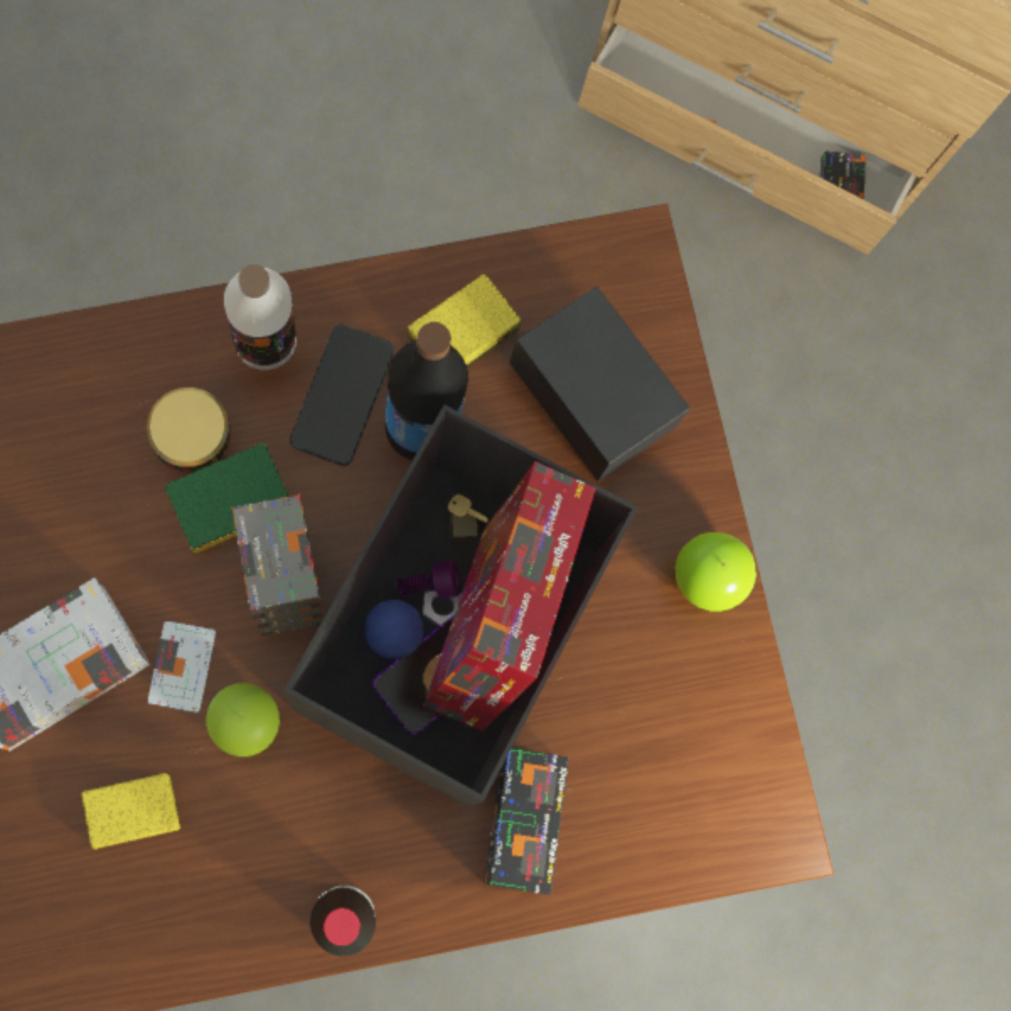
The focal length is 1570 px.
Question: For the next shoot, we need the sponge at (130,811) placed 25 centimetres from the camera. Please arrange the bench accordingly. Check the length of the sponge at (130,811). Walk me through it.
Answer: Depth ≈ 155.2 cm
Opposite edges: (87, 820), (174, 801)
Size in the image = √((174 - 87)² + (820 - 801)²) = 89 px
Actual size = depth · size in the image / focal length = 155.2 · 89 / 1570 = 8.8 cm
